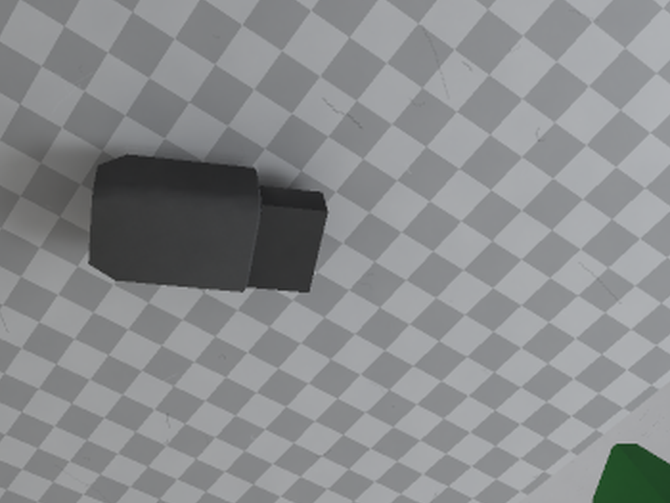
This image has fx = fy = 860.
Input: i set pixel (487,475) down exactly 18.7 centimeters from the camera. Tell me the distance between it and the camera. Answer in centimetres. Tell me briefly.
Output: It's 18.7 centimeters, as stated.
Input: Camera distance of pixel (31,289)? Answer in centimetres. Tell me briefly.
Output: 14.6 centimeters.
